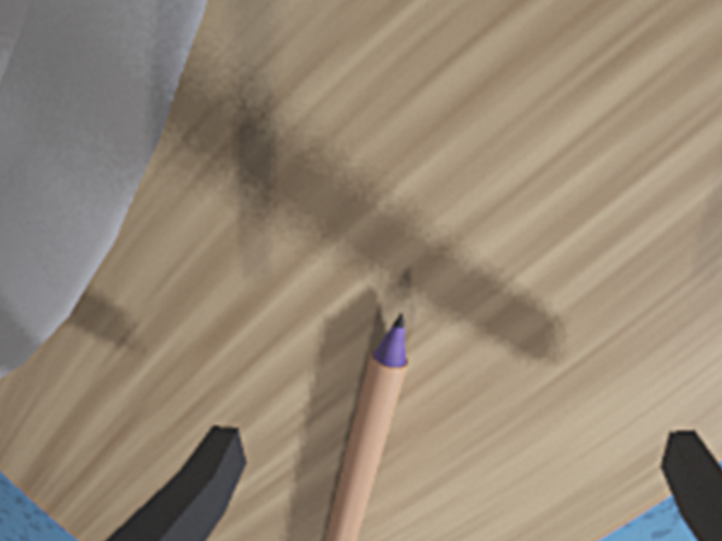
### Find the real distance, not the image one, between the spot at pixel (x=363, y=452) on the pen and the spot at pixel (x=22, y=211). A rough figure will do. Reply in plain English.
From the spot at pixel (x=363, y=452) on the pen to the spot at pixel (x=22, y=211) it is 10 cm.

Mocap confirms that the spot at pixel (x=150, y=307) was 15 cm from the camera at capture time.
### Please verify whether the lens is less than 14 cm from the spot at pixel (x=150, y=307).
no

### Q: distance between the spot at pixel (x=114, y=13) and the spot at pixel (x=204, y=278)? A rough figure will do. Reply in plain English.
Going straight from the spot at pixel (x=114, y=13) to the spot at pixel (x=204, y=278) covers 7 cm.

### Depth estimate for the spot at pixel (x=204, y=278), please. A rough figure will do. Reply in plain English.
Along the camera's viewing axis, the spot at pixel (x=204, y=278) is 14 cm out.

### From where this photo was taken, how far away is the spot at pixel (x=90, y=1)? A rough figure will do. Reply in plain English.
The z-distance from the camera to the spot at pixel (x=90, y=1) is 11 cm.

